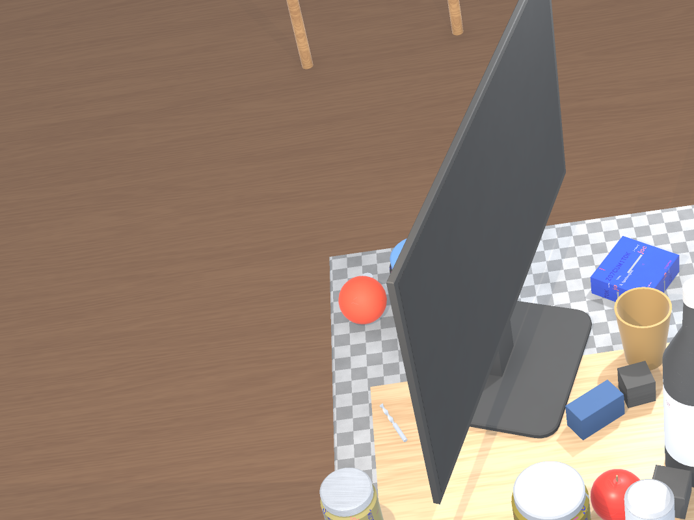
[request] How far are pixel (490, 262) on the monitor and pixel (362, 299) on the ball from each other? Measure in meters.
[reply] 0.29 meters.
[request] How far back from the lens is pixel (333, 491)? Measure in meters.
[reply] 1.58 meters.
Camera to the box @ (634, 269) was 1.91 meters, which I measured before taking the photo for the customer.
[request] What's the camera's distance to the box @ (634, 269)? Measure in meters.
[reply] 1.91 meters.
